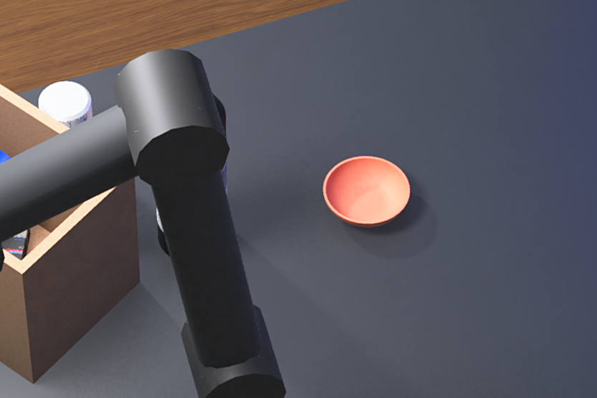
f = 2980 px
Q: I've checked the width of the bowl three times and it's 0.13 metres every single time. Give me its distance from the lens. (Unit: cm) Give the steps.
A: Actual span = 13.0 cm, as given
Edge pixels: (323, 191), (409, 191)
Span in pixels = 409 − 323 = 86 px
Depth = focal length × actual span / span in pixels = 2980 × 13.0 / 86 = 450.5 cm
